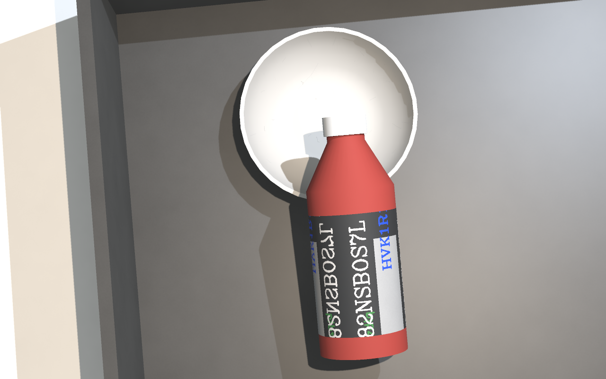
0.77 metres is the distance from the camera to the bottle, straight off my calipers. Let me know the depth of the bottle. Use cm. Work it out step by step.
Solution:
Depth: about 77.0 cm (from the question)
So the depth is 77.0 cm.
